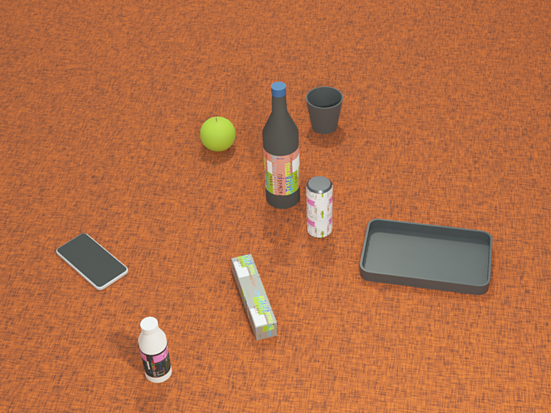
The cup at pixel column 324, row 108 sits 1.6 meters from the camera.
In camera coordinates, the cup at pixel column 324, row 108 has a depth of 1.6 meters.
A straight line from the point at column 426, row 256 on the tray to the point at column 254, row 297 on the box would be 0.28 meters long.
